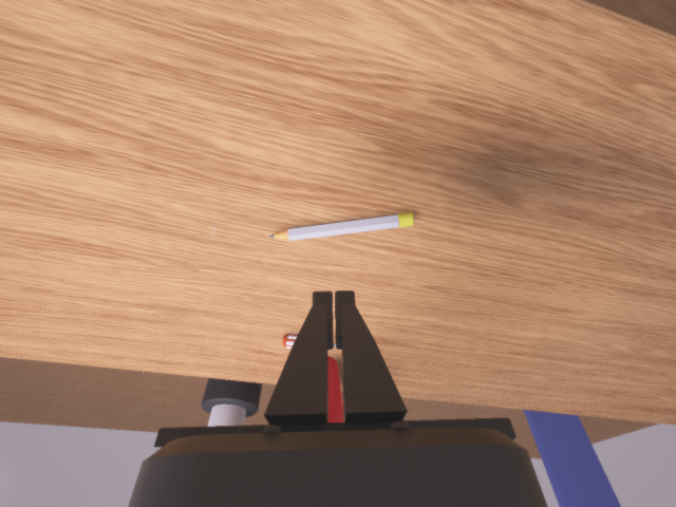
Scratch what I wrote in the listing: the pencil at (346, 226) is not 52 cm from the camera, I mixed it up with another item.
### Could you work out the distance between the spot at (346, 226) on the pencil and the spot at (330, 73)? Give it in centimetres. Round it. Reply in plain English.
Approximately 10 cm.

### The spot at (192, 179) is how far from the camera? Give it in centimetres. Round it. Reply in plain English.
22 cm.

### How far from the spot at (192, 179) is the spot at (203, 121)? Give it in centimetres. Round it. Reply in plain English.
Around 4 cm, point to point.

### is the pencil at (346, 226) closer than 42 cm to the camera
yes

